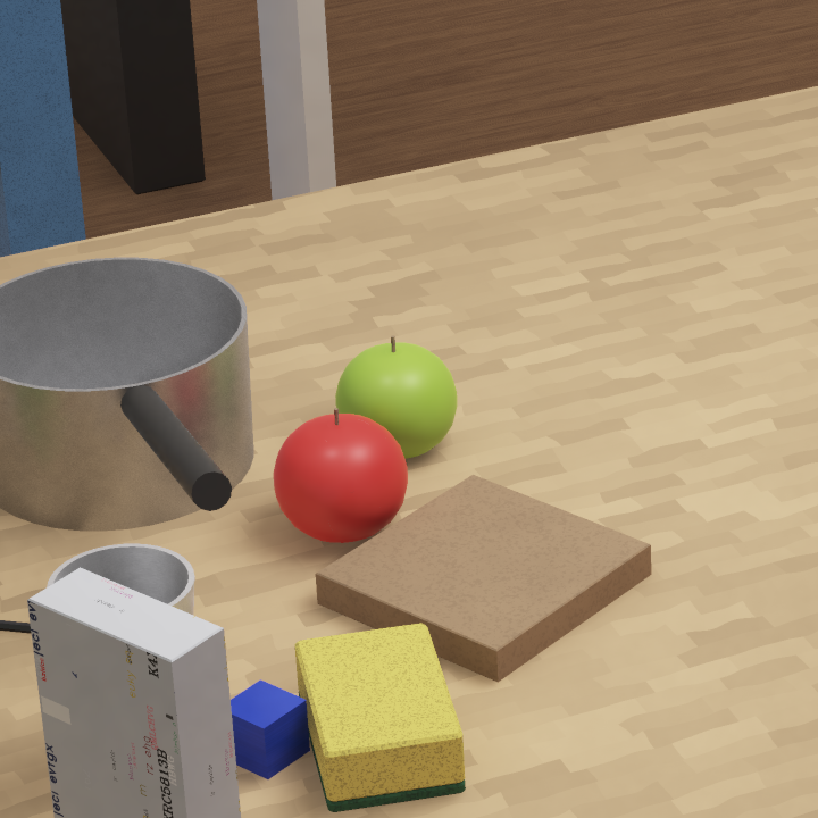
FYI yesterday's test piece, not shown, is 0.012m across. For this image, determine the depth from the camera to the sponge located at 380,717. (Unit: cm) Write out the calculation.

True span ≈ 7.5 cm
Edge pixels: (308, 727), (452, 705)
Span in the image = √((452 - 308)² + (727 - 705)²) = 146 px
Focal length ≈ 3330 px
Depth = focal length × true span / span in the image = 3330 × 7.5 / 146 = 171.1 cm
